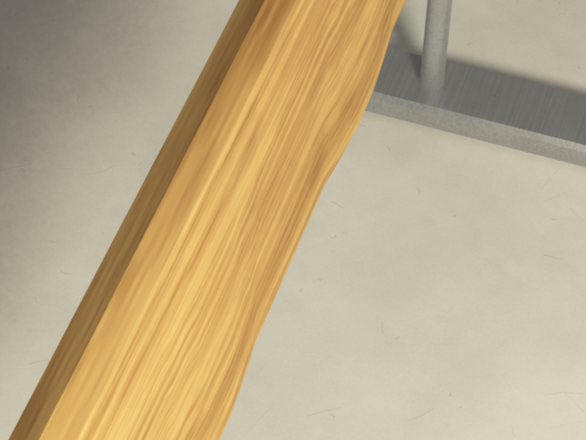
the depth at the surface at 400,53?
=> 81.6 cm
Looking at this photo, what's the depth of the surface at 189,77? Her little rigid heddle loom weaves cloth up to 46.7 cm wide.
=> 82.2 cm
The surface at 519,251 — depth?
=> 76.4 cm
